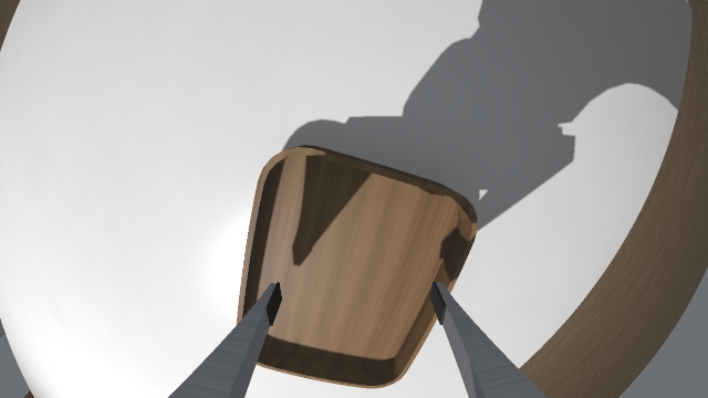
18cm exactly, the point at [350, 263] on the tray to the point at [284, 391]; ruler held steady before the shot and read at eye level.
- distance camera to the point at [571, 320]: 160cm
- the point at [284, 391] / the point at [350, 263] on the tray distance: 18cm
